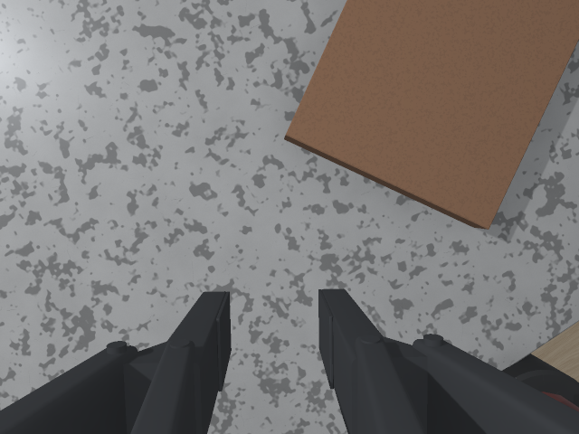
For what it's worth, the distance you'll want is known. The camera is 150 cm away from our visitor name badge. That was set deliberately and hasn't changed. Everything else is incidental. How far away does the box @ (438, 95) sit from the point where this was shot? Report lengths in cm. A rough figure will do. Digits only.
34
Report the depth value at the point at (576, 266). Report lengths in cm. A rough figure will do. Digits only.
38
